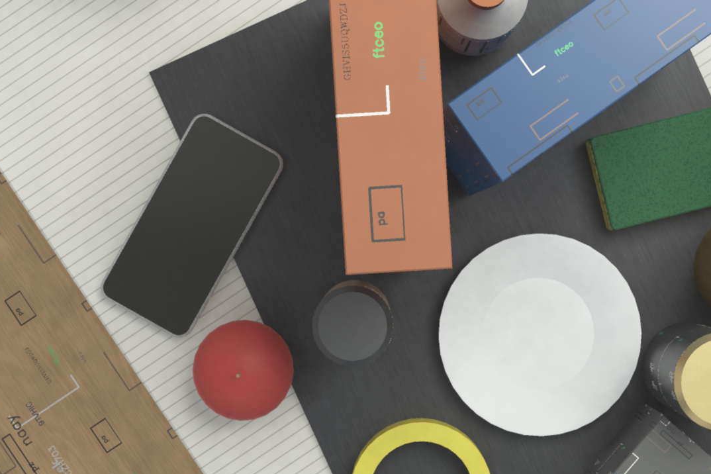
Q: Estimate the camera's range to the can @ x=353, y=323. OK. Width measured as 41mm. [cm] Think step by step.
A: Physical size = 4.1 cm (as stated)
Edges: (324, 353), (383, 294)
Apparent size = sqrt((383 - 324)**2 + (353 - 294)**2) = 83 px
Focal length ~ 1460 px
Depth = focal length * physical size / apparent size = 1460 * 4.1 / 83 = 72.1 cm
